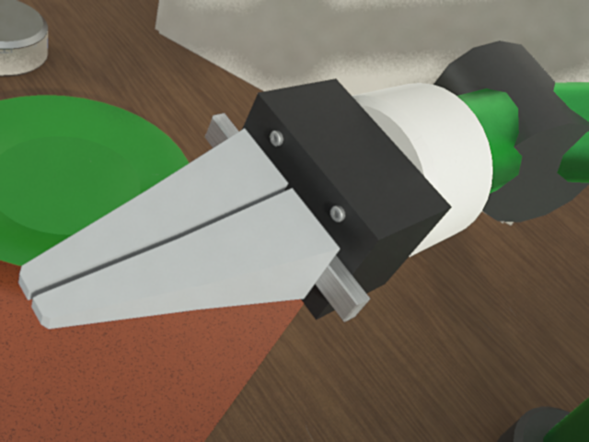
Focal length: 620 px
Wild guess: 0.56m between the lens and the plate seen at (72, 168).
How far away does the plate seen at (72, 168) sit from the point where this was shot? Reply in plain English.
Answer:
Seen from the camera, the plate seen at (72, 168) lies at a depth of 0.485m.
